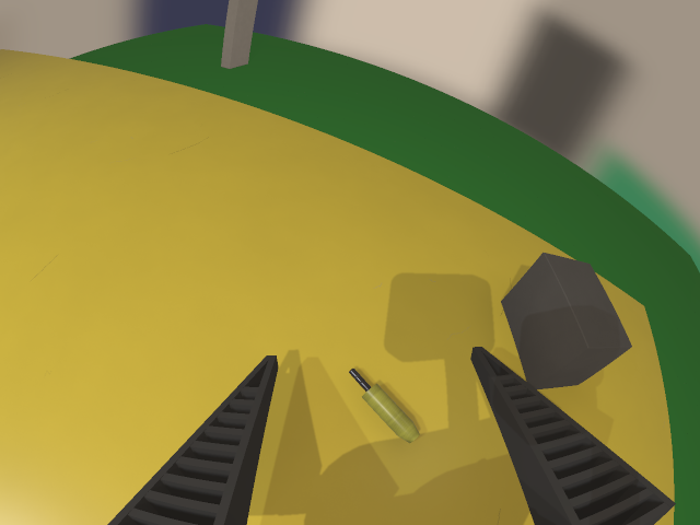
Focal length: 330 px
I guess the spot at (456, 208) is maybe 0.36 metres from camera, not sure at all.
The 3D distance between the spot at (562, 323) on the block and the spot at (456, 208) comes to 0.16 metres.
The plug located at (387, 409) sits 0.15 metres from the camera.
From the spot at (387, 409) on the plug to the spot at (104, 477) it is 0.14 metres.
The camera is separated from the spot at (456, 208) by 0.3 metres.
